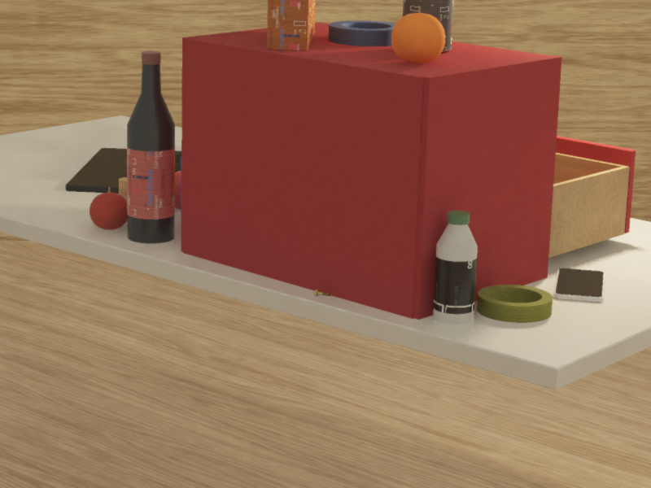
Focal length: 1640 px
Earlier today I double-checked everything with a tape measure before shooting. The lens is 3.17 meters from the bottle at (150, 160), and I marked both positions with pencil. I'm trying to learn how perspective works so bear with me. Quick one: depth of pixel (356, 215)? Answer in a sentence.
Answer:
It's 2.83 meters away.
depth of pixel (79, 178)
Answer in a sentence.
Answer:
That's 3.68 meters.
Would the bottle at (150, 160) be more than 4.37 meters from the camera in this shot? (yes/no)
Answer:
no
